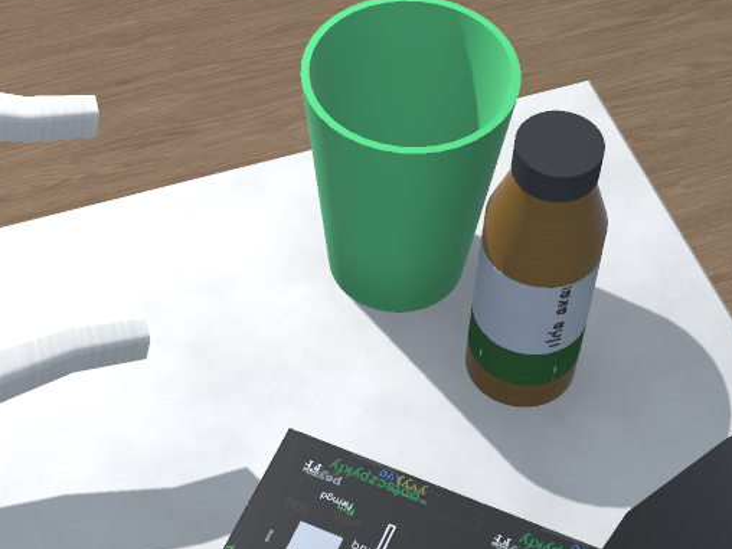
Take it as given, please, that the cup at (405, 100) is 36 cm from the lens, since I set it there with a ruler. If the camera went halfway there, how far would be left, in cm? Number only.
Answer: 18
